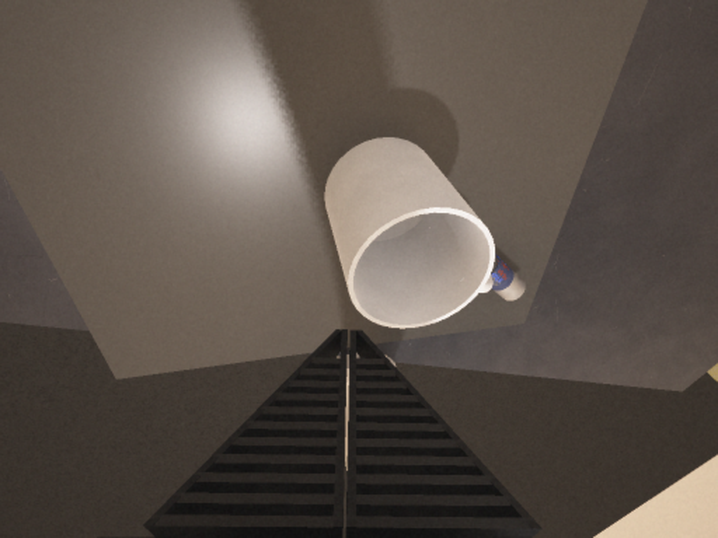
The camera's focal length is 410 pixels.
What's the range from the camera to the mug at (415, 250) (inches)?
12.9 in
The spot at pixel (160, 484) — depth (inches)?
88.1 in
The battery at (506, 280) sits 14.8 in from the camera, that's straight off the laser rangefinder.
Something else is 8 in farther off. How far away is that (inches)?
22.8 in
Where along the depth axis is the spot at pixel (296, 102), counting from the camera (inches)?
10.6 in
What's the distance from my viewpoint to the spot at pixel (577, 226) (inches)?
15.2 in
